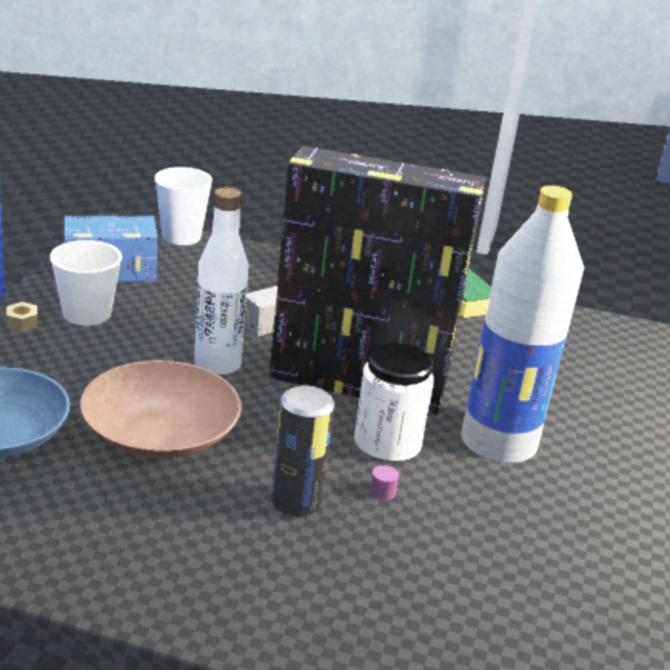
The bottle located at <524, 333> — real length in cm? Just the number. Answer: 31.5
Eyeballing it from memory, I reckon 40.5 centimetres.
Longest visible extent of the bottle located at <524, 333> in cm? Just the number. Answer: 31.5
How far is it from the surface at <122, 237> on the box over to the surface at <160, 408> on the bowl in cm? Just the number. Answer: 33.7
